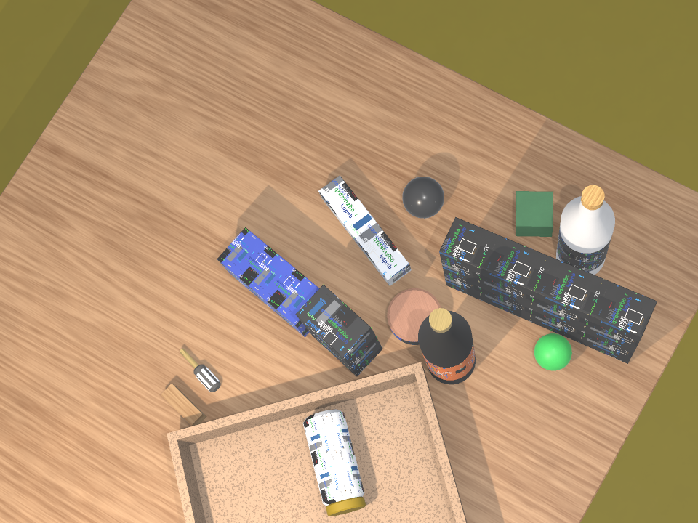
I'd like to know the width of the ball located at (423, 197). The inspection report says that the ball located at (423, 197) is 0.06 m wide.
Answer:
0.06 m
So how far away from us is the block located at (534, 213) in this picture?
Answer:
about 1.75 m
